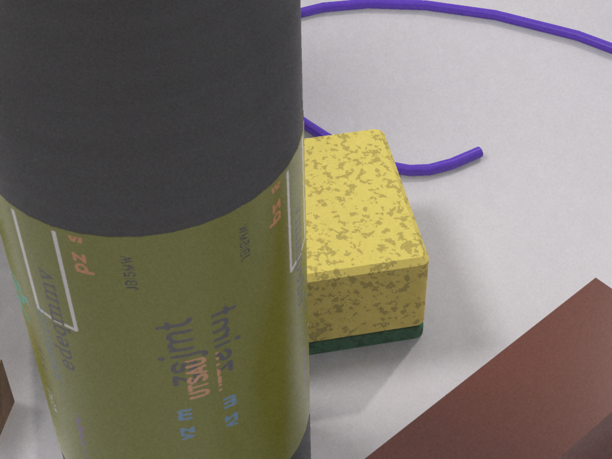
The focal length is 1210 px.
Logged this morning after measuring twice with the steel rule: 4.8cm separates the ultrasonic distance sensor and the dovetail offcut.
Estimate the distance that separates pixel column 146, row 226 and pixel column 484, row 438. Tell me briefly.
14.7cm

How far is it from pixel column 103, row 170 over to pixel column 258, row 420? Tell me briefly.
They're about 10.2cm apart.

